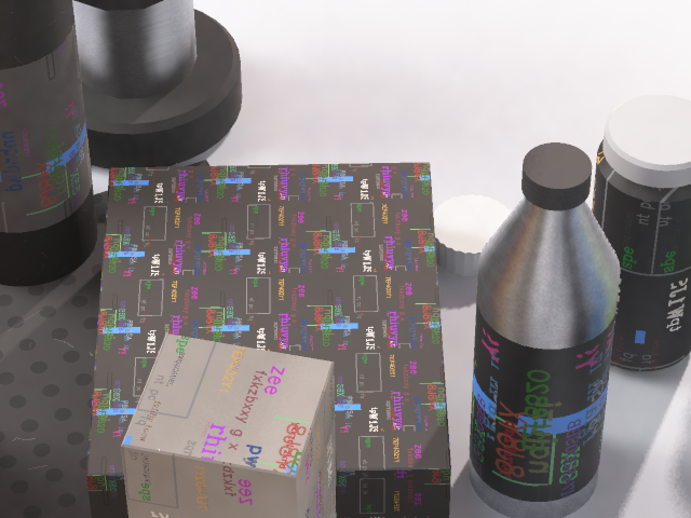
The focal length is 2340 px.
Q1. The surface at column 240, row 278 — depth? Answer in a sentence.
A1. The z-distance from the camera to the surface at column 240, row 278 is 1.163 metres.

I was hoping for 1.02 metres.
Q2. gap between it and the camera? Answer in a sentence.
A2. The depth of the surface at column 240, row 278 is 1.163 metres.

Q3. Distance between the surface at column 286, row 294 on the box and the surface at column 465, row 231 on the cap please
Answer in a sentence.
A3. As the crow flies, the surface at column 286, row 294 on the box to the surface at column 465, row 231 on the cap is 0.14 metres.

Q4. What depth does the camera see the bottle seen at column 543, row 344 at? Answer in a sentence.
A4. Relative to the camera, the bottle seen at column 543, row 344 sits at a depth of 1.047 metres.

